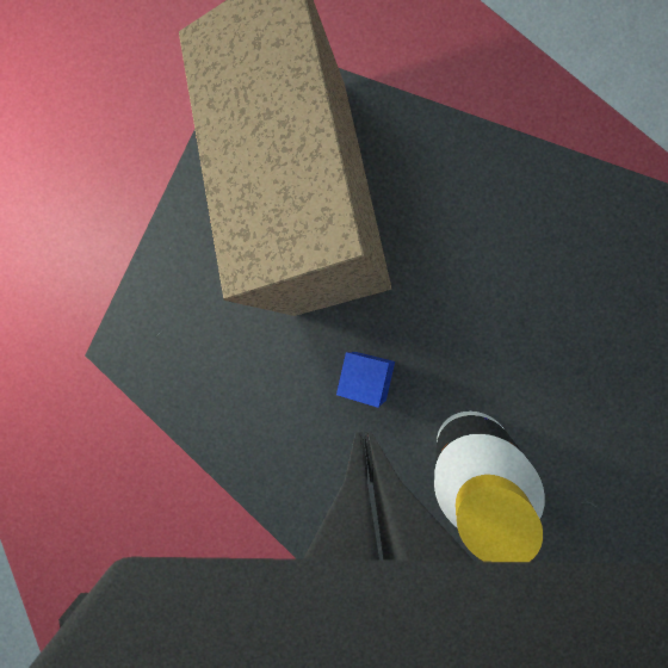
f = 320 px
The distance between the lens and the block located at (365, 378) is 22 cm.
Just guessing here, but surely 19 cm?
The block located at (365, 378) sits 22 cm from the camera.
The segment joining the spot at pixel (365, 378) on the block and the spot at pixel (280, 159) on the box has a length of 14 cm.
